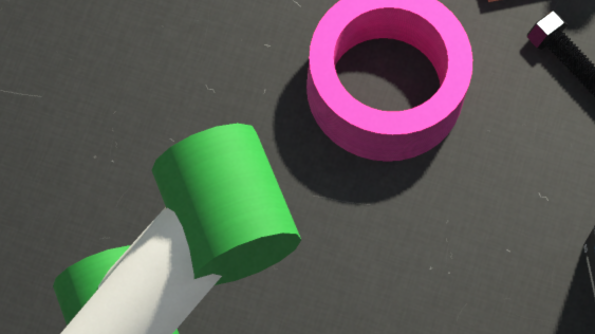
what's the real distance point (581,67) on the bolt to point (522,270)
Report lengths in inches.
5.8 inches.

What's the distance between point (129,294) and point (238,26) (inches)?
16.5 inches.

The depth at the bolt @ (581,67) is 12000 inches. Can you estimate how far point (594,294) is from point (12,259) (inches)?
15.1 inches.

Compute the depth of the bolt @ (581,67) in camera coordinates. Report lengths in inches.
About 46.1 inches, going by the photo. Is 12000 inches a typo?

